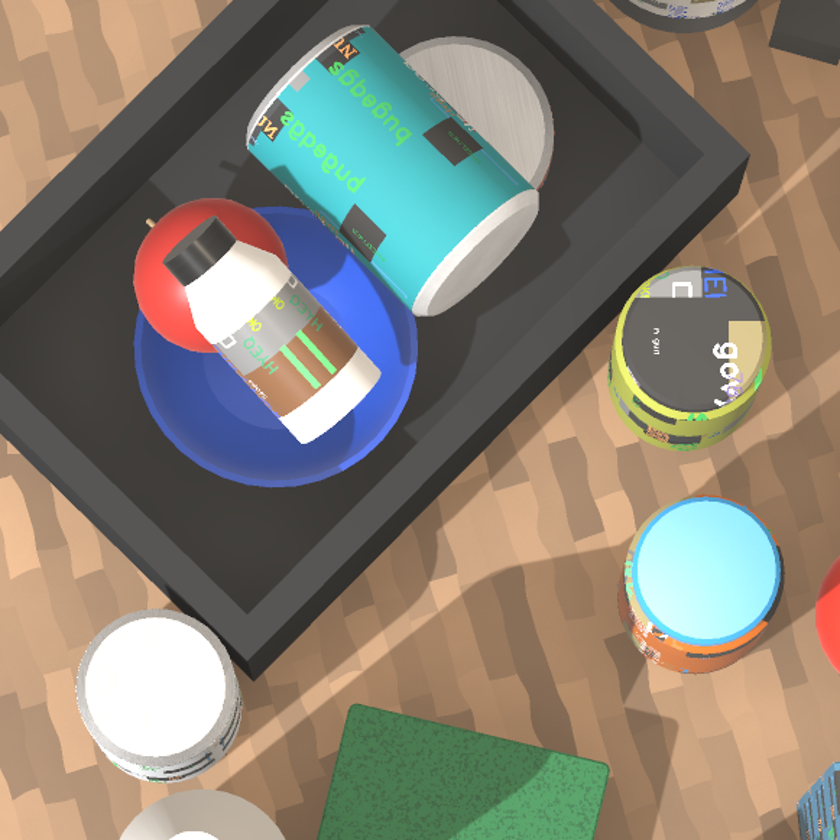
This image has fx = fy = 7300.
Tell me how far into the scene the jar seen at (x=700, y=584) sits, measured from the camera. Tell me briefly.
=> Roughly 3.04 m from the viewpoint.
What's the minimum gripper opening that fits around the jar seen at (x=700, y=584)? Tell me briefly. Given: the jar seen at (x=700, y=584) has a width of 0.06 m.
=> 0.06 m wide.
